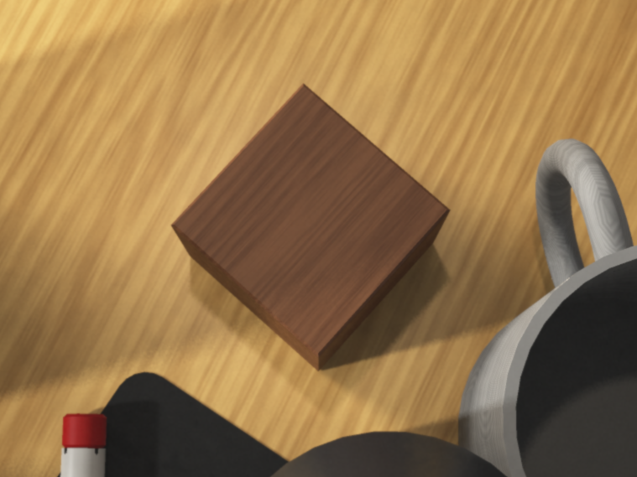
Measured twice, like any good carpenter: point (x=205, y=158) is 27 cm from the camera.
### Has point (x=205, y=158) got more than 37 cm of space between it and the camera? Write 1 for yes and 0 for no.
0

